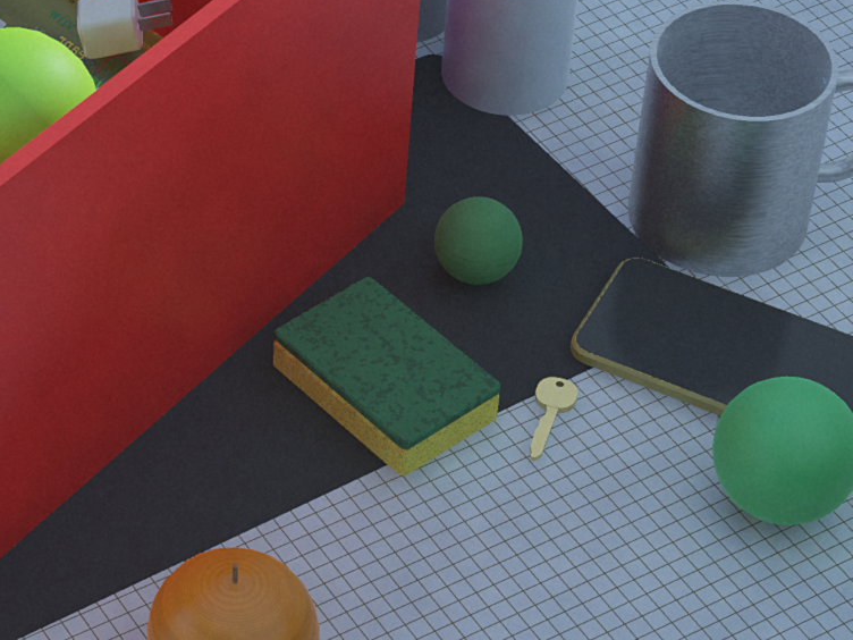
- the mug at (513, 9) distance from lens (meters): 1.58
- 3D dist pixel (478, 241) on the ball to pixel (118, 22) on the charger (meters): 0.21
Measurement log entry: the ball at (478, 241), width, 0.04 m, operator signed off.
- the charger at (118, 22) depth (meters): 1.36
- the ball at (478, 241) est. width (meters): 0.04
